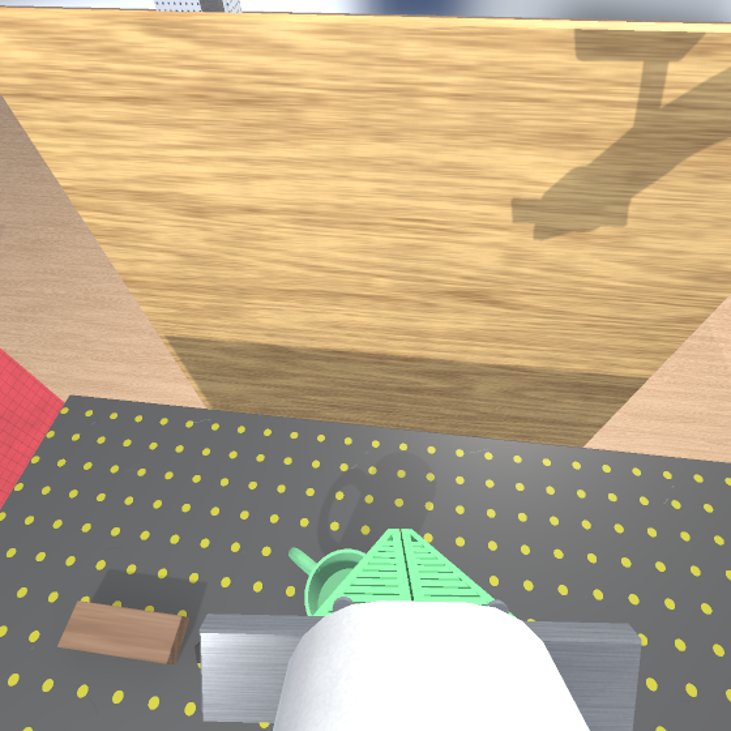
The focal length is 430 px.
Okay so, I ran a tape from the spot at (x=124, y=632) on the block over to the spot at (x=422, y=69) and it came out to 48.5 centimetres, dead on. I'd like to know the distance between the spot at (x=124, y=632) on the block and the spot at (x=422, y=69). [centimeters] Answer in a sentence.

The distance from the spot at (x=124, y=632) on the block to the spot at (x=422, y=69) is 48.5 centimetres.

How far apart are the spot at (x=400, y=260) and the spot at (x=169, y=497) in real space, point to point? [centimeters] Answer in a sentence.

Measured point to point, the spot at (x=400, y=260) and the spot at (x=169, y=497) are 33.9 centimetres apart.

